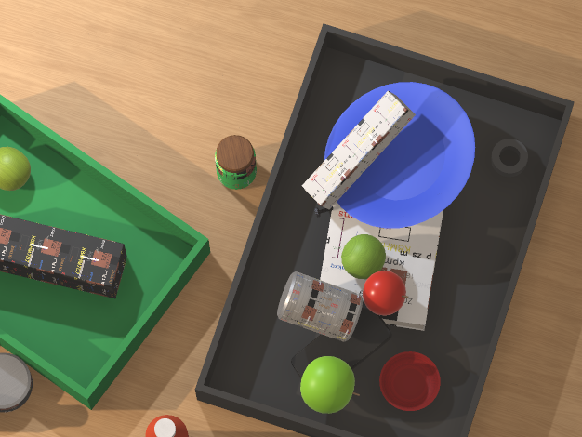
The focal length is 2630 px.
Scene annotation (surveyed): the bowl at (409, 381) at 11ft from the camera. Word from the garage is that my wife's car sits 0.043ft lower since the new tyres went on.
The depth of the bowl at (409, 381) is 11ft.
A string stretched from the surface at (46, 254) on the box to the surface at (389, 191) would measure 1.5ft.
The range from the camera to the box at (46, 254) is 11ft.
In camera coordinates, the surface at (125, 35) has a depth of 11.5ft.
